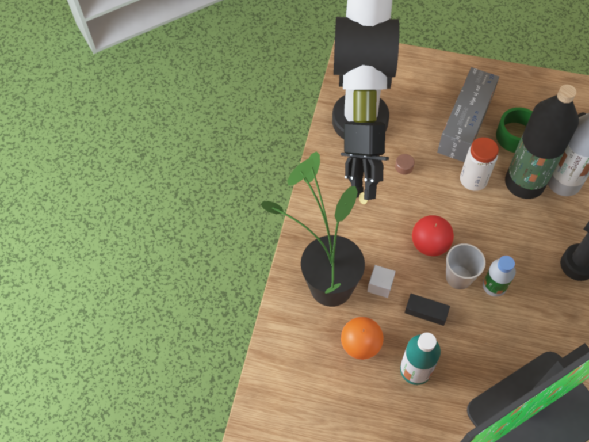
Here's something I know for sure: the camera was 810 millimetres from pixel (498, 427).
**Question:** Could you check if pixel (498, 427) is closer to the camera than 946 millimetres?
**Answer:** yes

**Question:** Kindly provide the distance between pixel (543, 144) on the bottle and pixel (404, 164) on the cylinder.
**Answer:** 235 millimetres

